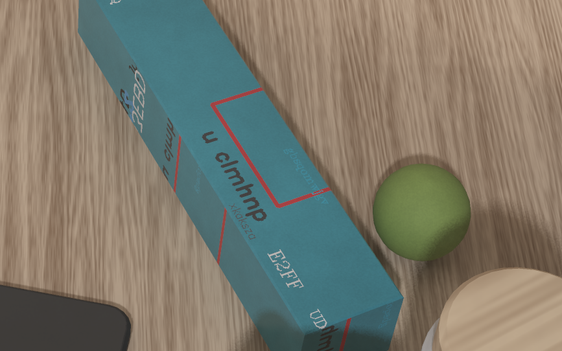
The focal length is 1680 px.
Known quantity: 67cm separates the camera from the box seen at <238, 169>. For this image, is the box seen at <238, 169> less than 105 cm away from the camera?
Yep.
